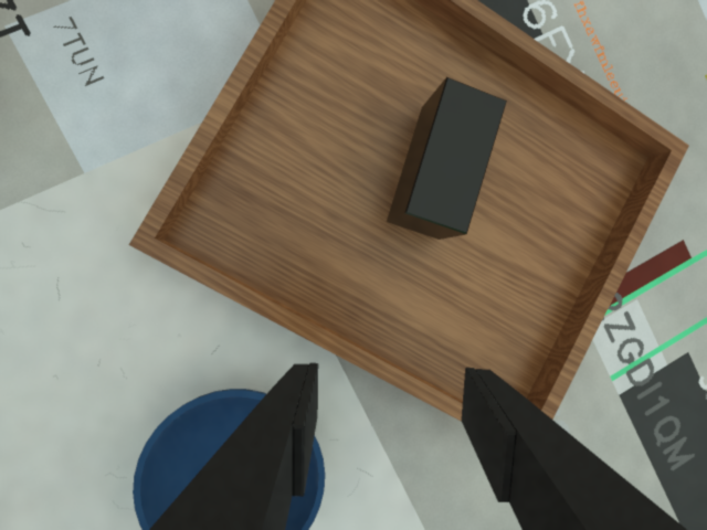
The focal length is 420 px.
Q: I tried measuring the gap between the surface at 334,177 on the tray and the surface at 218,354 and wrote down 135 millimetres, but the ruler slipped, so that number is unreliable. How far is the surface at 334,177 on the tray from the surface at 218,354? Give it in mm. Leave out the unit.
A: 106
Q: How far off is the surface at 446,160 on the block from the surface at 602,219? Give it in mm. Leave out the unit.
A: 114
